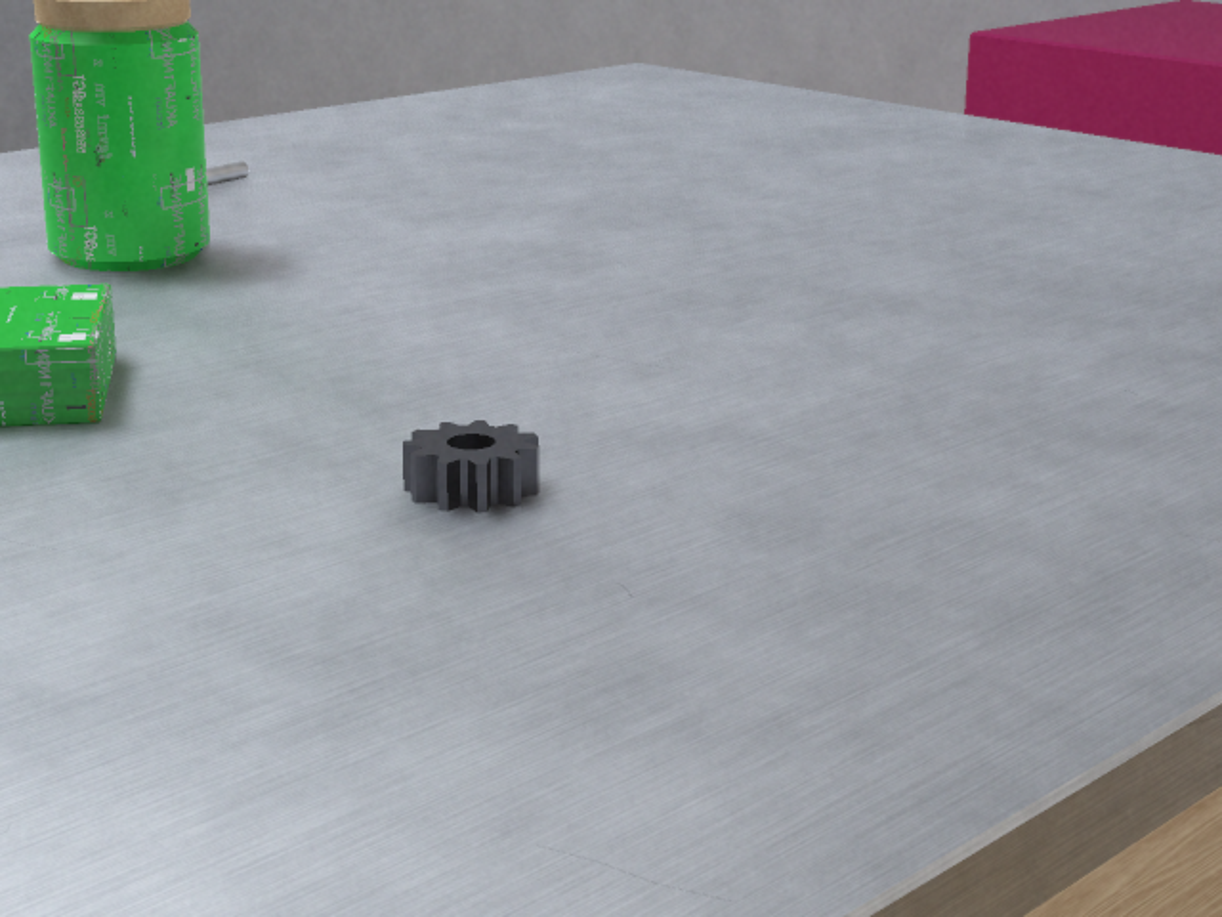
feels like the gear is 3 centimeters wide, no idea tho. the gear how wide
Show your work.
Distance from the camera ≈ 65.1 cm
Edge pixels: (403, 466), (537, 466)
Span in pixels = 537 - 403 = 134 px
Focal length ≈ 2040 px
Real span = distance from the camera · span in pixels / focal length = 65.1 · 134 / 2040 = 4.3 cm
